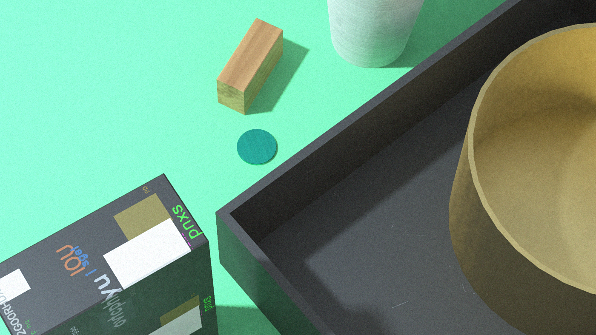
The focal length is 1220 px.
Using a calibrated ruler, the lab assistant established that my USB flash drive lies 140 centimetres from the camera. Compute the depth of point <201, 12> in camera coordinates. 81.4 centimetres.
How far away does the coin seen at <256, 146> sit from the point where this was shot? 76.8 centimetres.
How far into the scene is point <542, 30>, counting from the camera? 81.1 centimetres.
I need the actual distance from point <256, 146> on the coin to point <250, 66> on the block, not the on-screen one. 5.1 centimetres.
